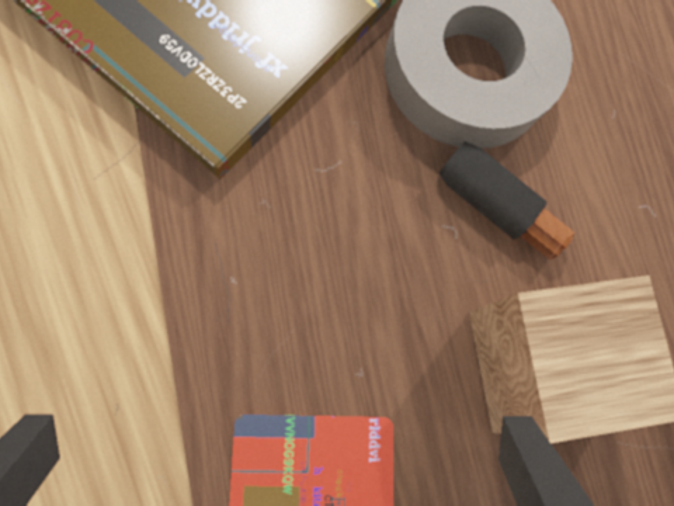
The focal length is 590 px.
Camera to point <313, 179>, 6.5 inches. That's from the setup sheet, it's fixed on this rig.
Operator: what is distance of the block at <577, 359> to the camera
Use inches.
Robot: roughly 5.1 inches
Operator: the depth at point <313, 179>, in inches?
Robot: 6.5 inches
